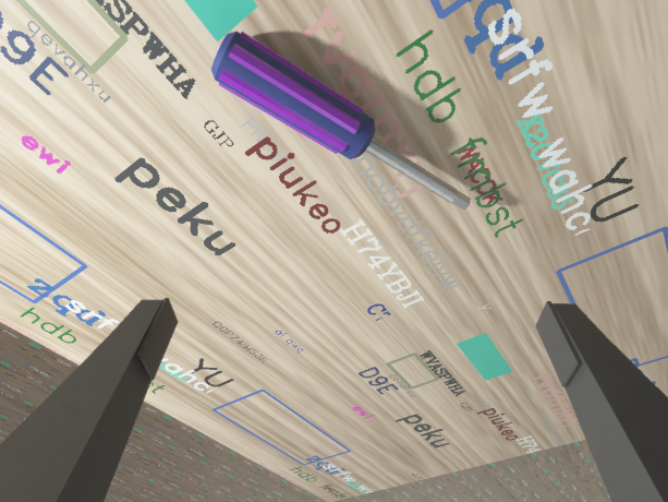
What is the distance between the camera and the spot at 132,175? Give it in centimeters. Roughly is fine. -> 24 cm
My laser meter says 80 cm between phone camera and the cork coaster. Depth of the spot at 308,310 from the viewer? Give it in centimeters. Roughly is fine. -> 31 cm
